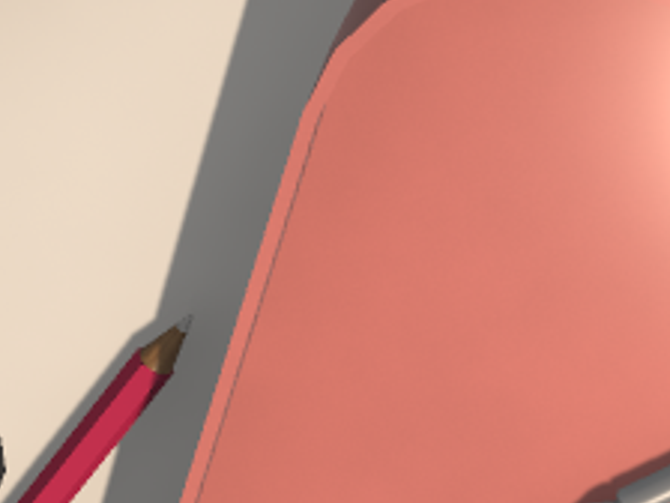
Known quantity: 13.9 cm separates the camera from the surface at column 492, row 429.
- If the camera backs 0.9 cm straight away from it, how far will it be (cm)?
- 14.8 cm.
